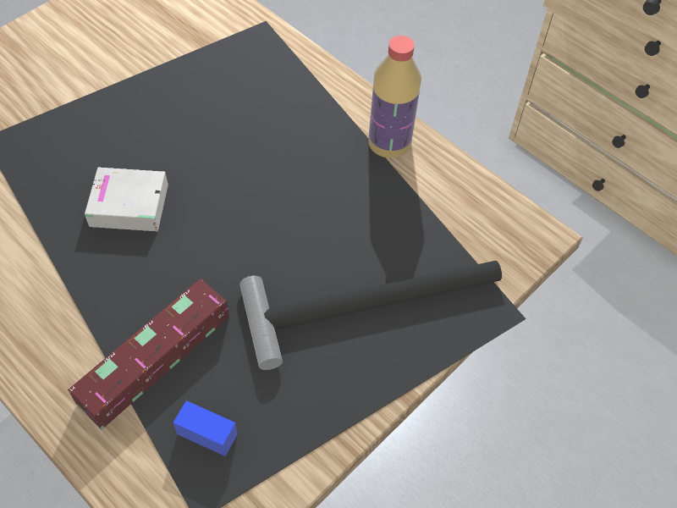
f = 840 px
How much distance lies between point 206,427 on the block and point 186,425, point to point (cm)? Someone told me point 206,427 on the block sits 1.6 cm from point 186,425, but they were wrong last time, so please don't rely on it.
2.1 cm
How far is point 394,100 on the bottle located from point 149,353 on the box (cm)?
42 cm
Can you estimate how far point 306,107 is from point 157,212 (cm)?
26.9 cm
